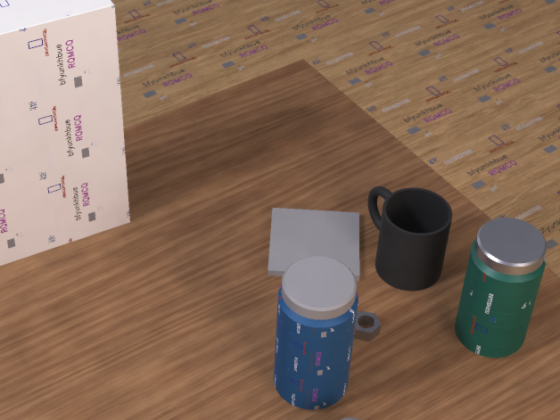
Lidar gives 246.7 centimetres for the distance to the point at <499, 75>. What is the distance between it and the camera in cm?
246.7
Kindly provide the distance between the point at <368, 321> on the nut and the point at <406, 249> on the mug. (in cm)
8
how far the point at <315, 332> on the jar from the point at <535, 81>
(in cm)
161.1
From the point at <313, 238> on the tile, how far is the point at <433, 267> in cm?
13.4
